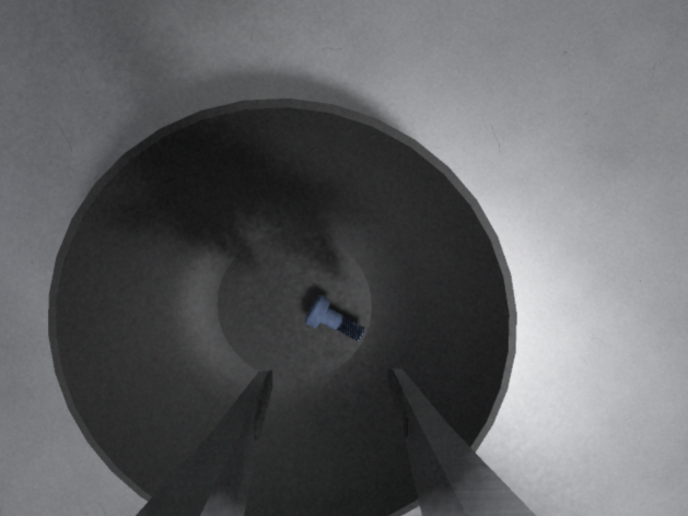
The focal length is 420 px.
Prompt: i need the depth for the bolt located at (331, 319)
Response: I'd say 195mm.

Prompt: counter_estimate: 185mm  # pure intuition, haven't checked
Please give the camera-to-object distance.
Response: Estimated at 195mm.

